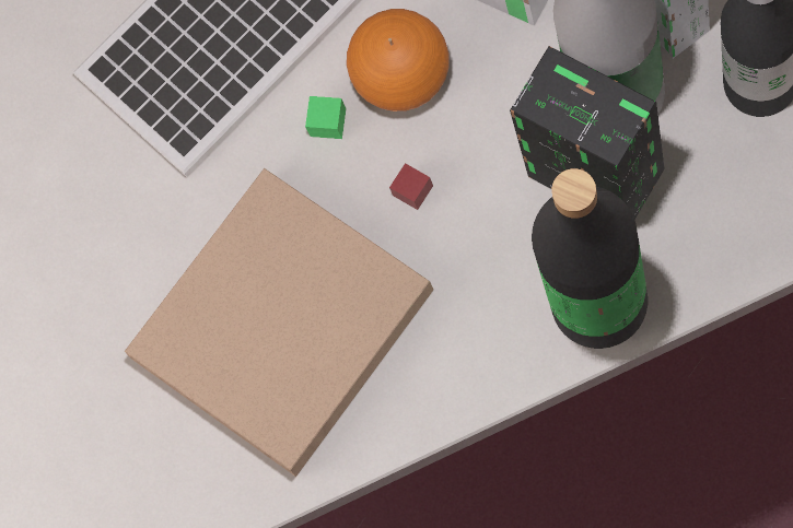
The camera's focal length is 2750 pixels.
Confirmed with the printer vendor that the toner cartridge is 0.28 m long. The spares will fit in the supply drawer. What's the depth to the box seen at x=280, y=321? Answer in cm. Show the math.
True size ≈ 16.8 cm
Edges: (195, 257), (365, 382)
Apparent size = sqrt((365 - 195)^2 + (382 - 257)^2) = 211 px
Depth = focal length * true size / apparent size = 2750 * 16.8 / 211 = 219.0 cm
